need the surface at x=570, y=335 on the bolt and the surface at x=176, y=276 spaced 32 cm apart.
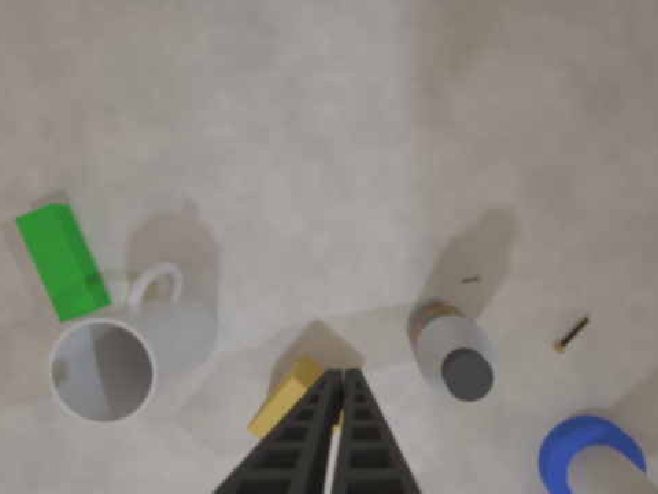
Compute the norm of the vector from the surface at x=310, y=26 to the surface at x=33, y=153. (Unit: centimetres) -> 28.3
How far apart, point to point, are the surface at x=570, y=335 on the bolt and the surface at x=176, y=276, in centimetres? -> 35.5
